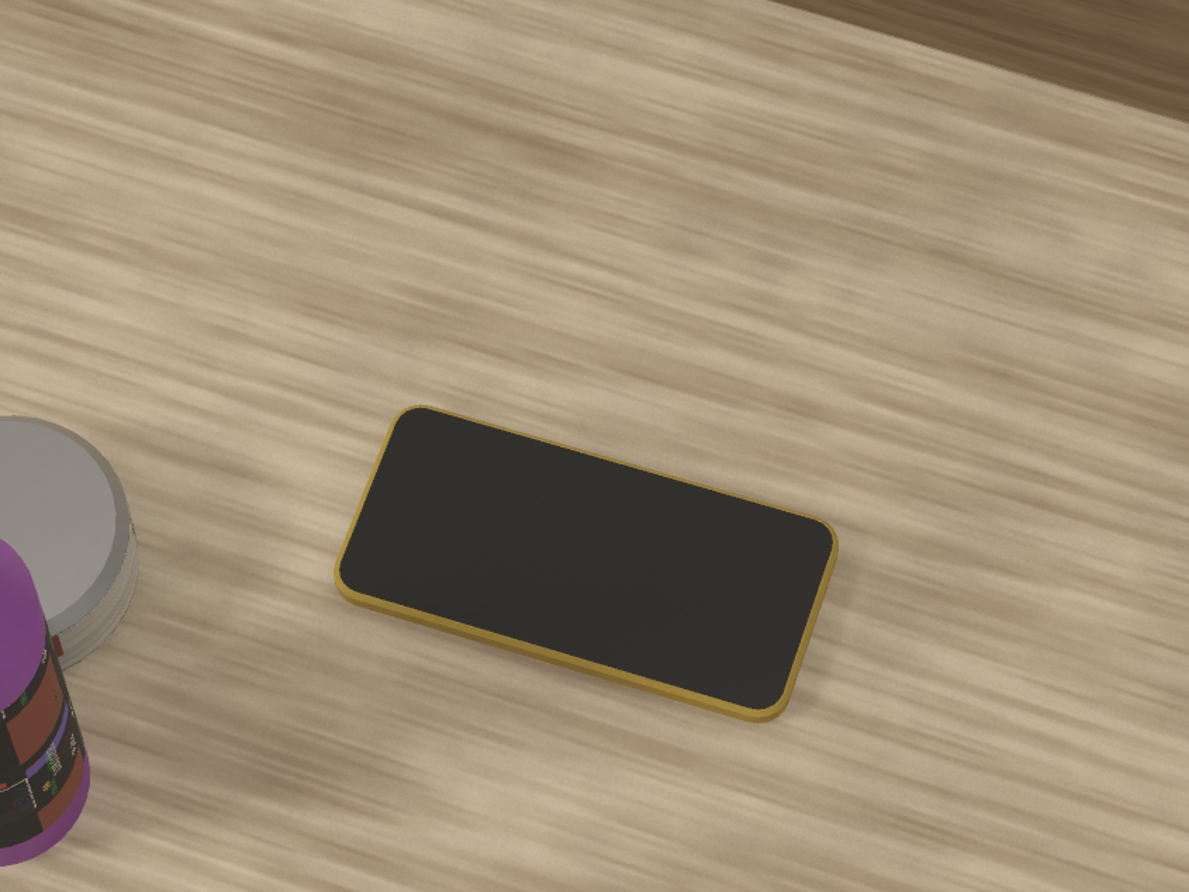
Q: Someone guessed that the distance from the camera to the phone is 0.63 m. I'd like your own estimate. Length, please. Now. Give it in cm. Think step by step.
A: Depth ≈ 134.2 cm
Edges: (364, 495), (812, 628)
Span in the image = √((812 - 364)² + (628 - 495)²) = 467 px
Focal length ≈ 4100 px
Actual span = depth × span in the image / focal length = 134.2 × 467 / 4100 = 15.3 cm
